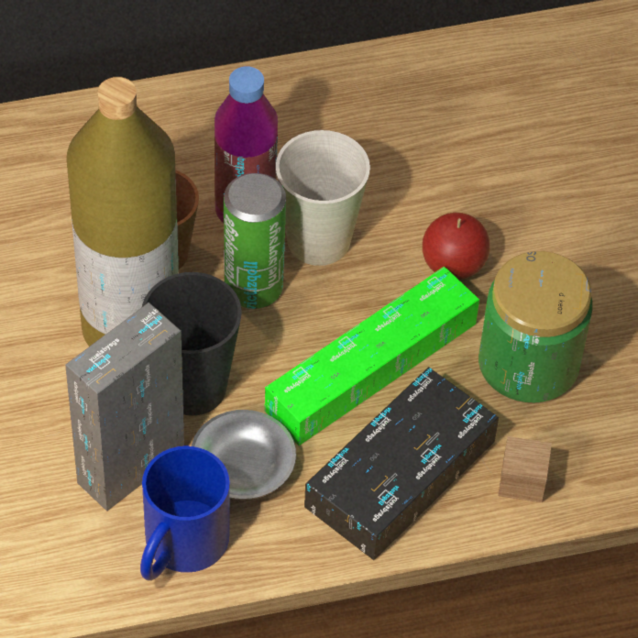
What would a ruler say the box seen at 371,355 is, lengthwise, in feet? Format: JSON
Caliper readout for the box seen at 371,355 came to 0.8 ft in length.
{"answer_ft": 0.8}

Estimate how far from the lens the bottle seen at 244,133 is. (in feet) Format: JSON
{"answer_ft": 7.9}

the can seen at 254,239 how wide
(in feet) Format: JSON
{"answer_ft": 0.2}

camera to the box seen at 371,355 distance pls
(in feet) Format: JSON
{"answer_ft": 7.8}

